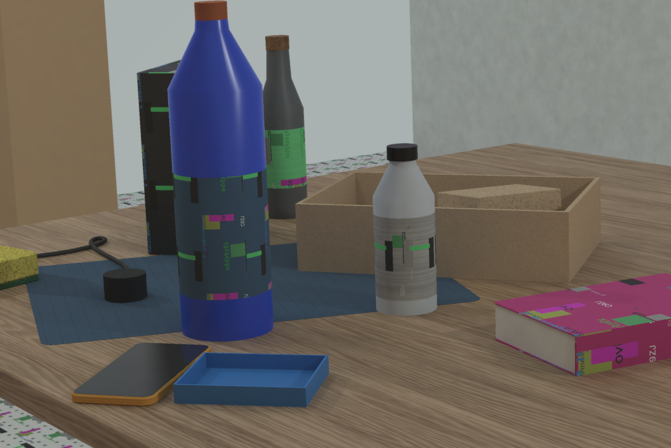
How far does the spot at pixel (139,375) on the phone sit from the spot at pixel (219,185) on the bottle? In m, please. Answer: 0.2
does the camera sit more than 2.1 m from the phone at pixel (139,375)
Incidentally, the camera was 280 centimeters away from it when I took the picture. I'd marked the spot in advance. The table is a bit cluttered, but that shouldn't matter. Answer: yes
